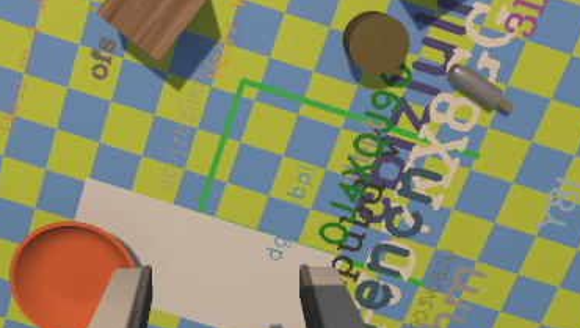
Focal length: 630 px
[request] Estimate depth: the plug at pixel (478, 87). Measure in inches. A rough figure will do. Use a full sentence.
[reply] Along the camera's viewing axis, the plug at pixel (478, 87) is 15 in out.
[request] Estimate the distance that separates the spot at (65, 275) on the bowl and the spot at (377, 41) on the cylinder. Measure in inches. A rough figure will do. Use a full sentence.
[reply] In the real scene, the spot at (65, 275) on the bowl and the spot at (377, 41) on the cylinder are separated by 9 in, point to point.
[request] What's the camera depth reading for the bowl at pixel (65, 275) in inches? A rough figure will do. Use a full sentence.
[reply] The distance between the lens and the bowl at pixel (65, 275) is 16 in.
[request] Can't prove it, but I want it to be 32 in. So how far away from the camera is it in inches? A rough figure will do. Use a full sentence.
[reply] The bowl at pixel (65, 275) is at a depth of 16 in.
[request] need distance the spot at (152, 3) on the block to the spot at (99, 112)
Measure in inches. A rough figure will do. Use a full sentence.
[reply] A string stretched from the spot at (152, 3) on the block to the spot at (99, 112) would measure 4 in.
